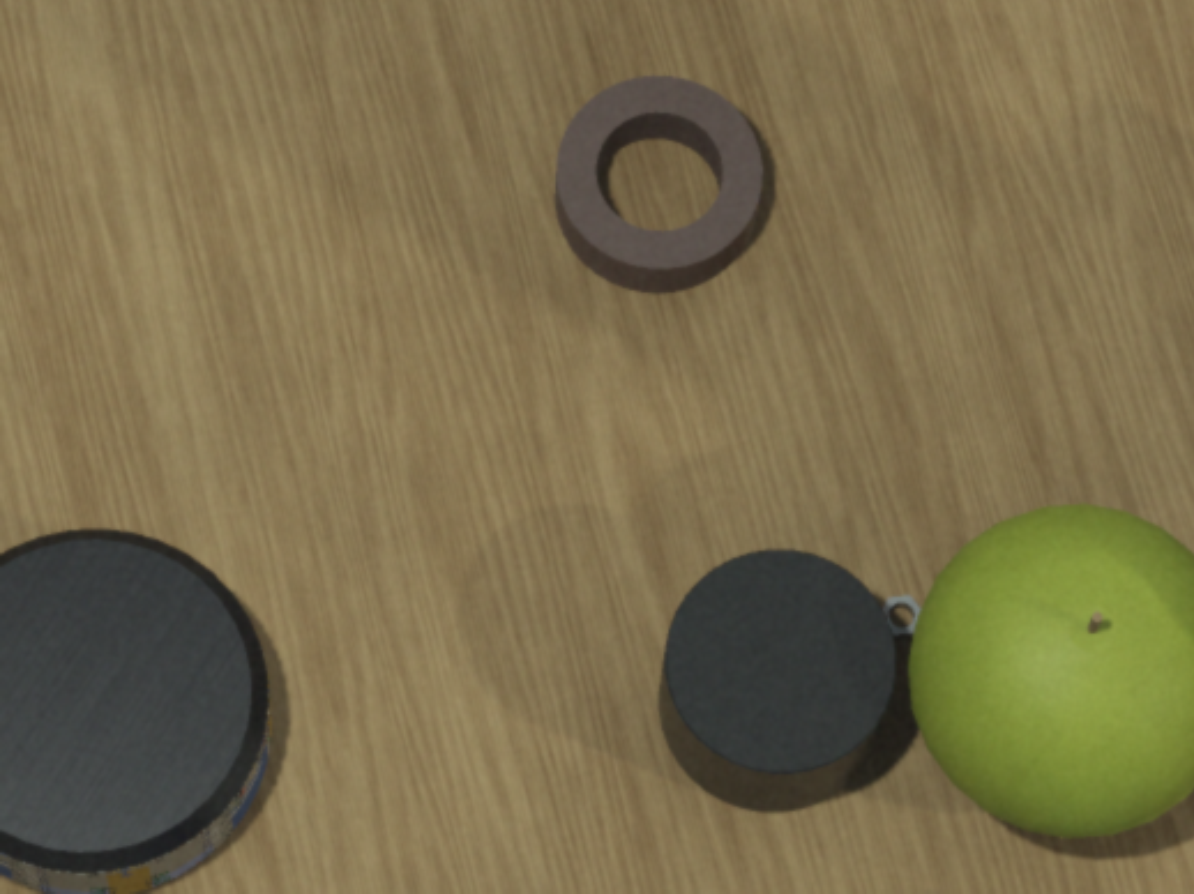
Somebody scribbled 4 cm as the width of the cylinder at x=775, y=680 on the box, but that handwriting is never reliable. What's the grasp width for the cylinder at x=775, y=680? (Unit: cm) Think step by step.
Distance ≈ 133.6 cm
Opposite edges: (665, 658), (889, 703)
Span in the image = sqrt((889 - 665)^2 + (703 - 658)^2) = 228 px
Focal length ≈ 5560 px
Physical span = distance * span in the image / focal length = 133.6 * 228 / 5560 = 5.5 cm
